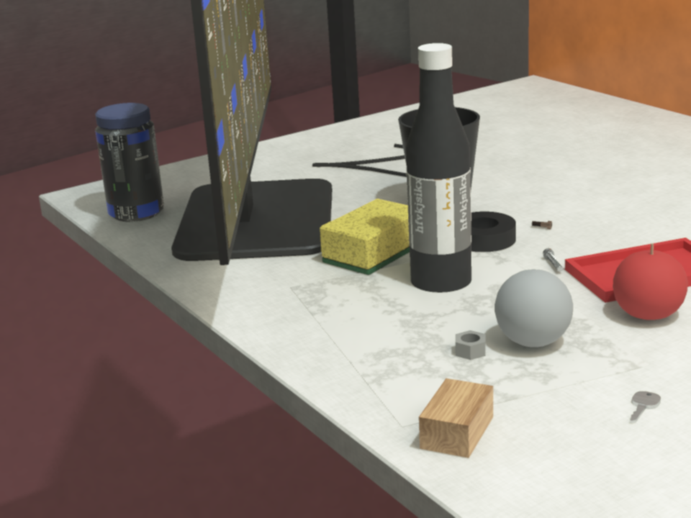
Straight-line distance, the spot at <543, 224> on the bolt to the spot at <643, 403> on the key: 0.373m.
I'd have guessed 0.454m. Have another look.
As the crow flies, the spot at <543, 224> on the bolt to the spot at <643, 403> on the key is 0.373m.
